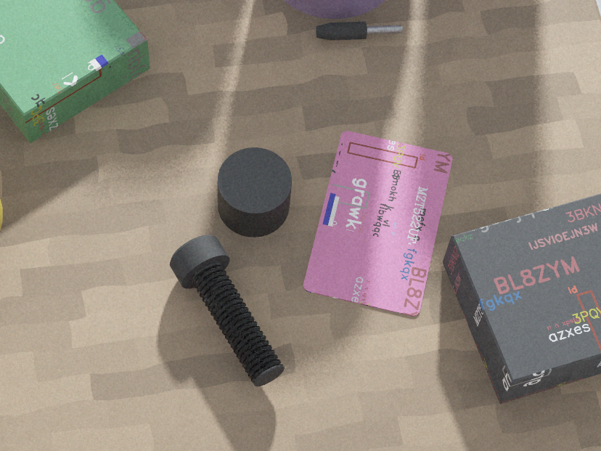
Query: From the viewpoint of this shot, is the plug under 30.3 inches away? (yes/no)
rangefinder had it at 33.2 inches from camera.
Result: No.
